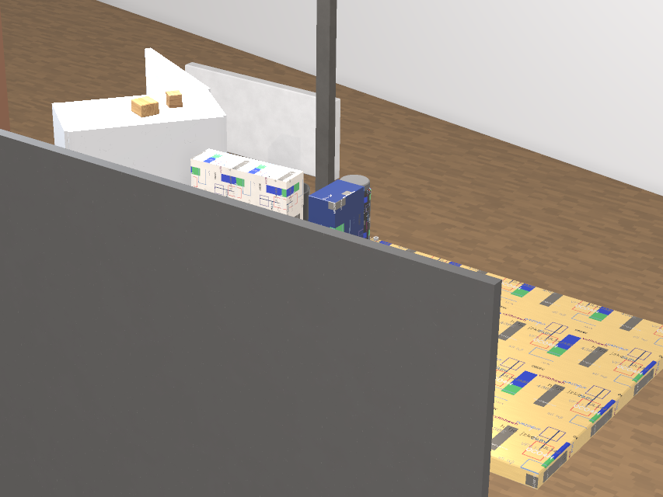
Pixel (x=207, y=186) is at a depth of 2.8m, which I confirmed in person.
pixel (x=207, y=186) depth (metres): 2.8
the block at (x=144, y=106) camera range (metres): 2.9
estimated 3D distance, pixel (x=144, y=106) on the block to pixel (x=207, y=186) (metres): 0.2
